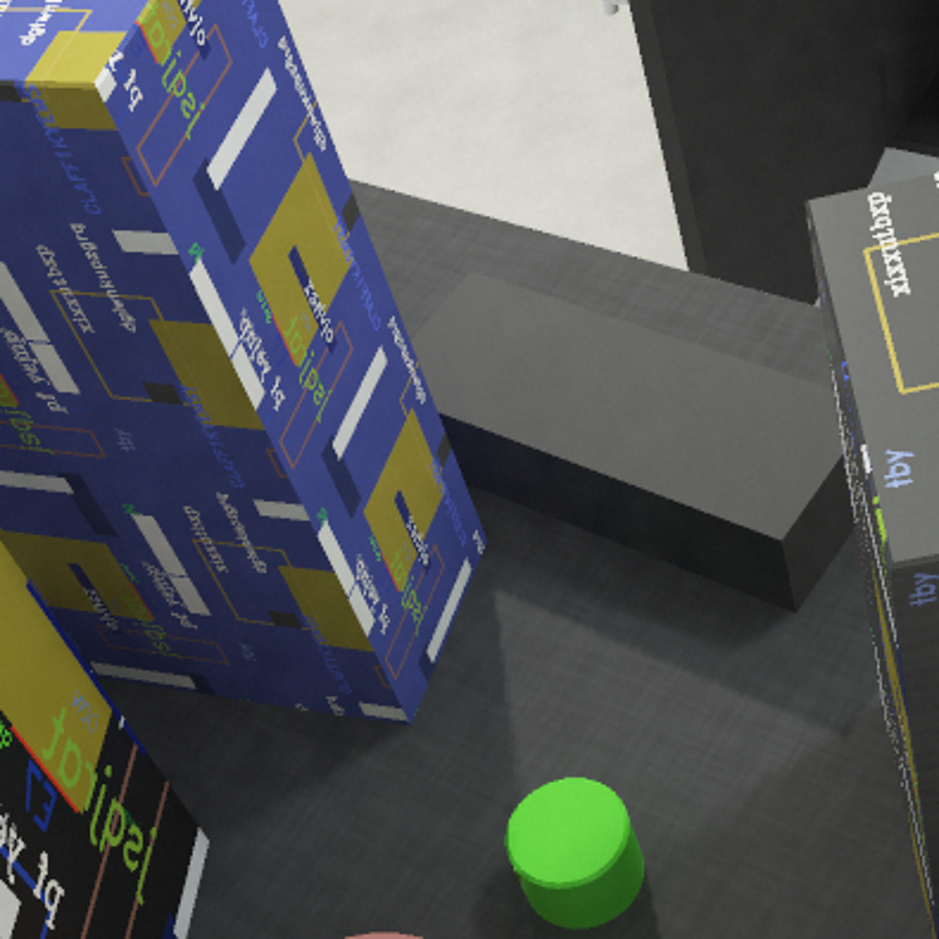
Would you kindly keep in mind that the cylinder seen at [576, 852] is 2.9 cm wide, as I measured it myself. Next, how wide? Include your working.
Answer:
Actual span: about 2.9 cm (from the question)
There's nothing to calculate: the width is 2.9 cm.
